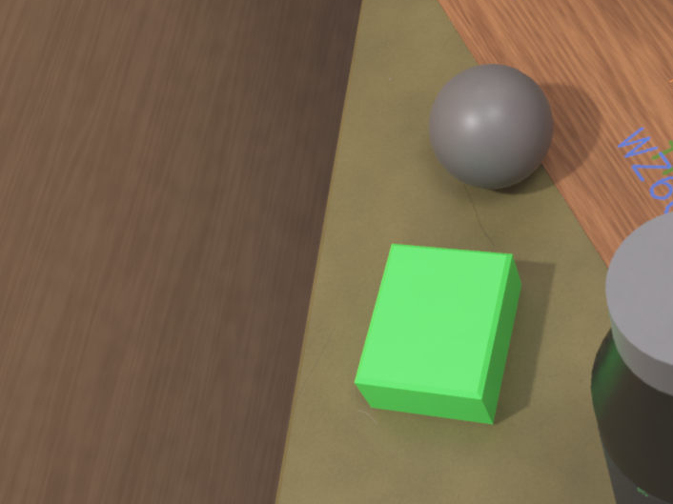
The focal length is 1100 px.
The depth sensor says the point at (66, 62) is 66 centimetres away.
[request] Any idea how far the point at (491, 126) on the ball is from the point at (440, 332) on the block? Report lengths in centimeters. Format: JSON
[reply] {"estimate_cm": 5.2}
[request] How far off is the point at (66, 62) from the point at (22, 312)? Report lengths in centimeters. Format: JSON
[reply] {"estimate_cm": 15.3}
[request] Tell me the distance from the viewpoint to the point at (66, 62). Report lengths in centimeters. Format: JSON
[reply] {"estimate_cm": 66}
